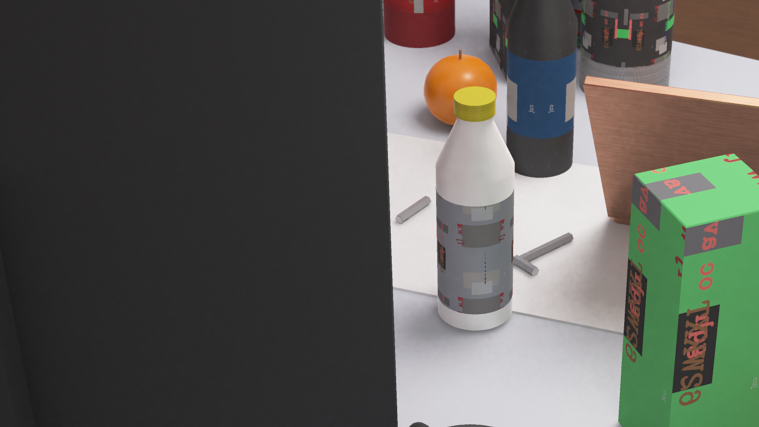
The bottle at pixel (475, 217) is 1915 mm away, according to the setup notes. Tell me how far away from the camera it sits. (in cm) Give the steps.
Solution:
Depth ≈ 191.5 cm (as stated)
Answer: 191.5 cm
